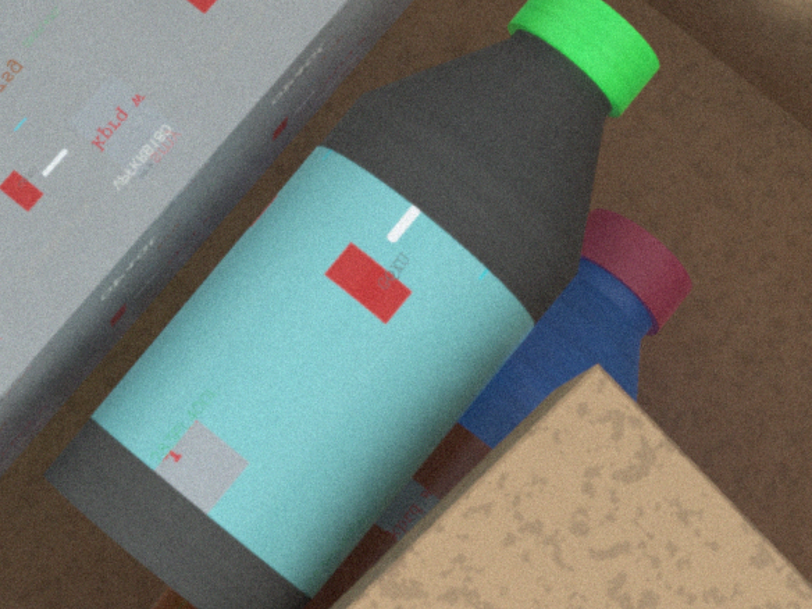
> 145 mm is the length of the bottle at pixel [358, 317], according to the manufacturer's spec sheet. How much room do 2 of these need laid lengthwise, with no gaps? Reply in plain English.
Going by the figure you gave, it's 290 mm.
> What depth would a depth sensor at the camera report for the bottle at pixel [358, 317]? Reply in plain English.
The camera is 493 mm from the bottle at pixel [358, 317].
